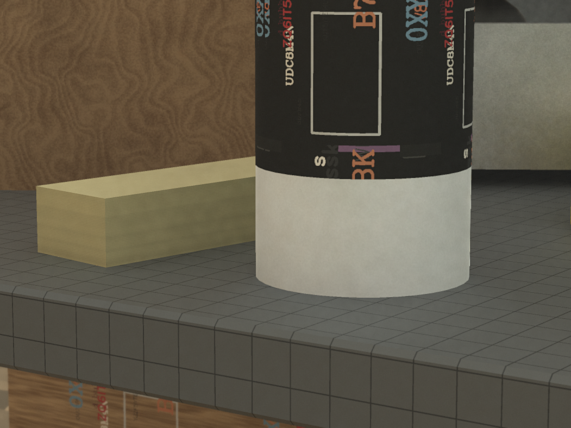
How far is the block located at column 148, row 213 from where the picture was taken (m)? Approximately 0.64 m
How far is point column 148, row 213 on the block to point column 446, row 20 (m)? Approximately 0.139 m
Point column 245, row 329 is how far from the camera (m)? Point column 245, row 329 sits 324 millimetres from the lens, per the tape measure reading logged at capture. 0.324 m
